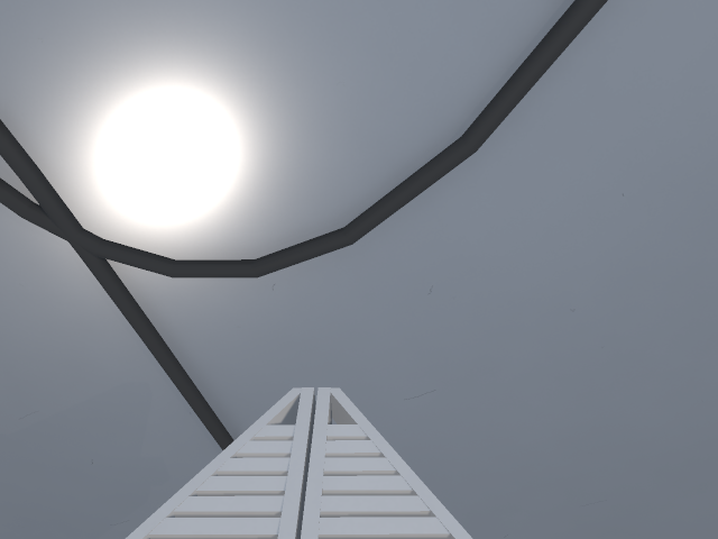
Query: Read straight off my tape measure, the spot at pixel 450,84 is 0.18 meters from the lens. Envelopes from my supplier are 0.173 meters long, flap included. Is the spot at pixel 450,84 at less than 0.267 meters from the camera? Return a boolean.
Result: true
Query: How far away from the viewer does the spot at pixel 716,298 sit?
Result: 0.225 meters
